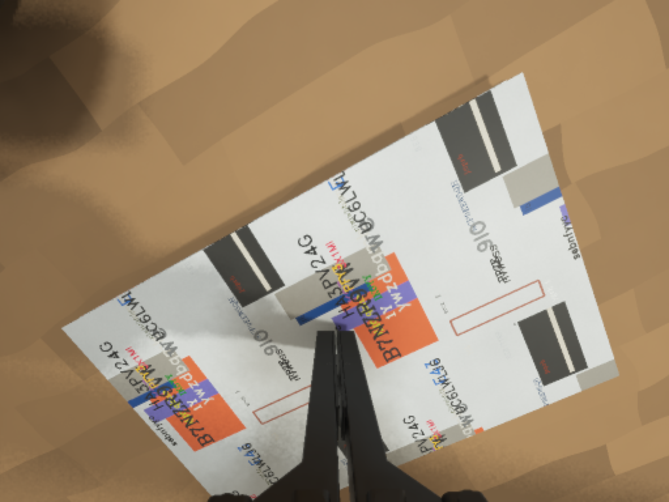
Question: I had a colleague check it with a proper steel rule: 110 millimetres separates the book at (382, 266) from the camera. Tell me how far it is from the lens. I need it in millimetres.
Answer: 110 millimetres

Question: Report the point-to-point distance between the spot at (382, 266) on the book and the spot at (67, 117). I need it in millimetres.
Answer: Approximately 124 millimetres

